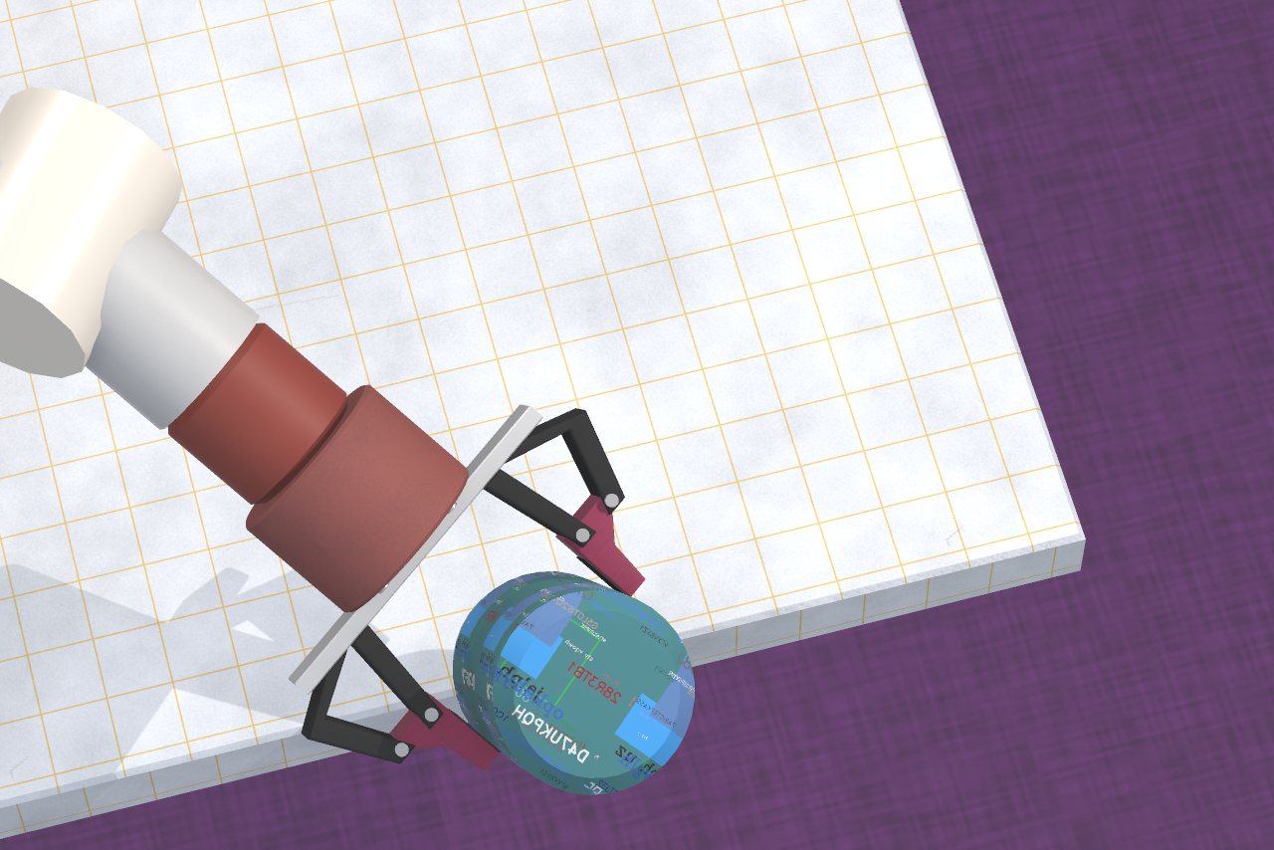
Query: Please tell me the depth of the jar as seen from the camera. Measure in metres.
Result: 1.53 m
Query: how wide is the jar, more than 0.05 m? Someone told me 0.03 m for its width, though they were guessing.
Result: Yes
